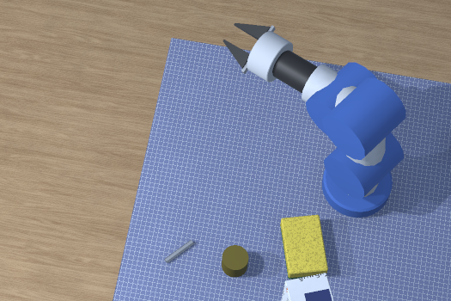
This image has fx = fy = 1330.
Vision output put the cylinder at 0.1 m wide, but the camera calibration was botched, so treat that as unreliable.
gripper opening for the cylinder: 0.05 m
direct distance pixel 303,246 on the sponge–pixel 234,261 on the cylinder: 0.13 m
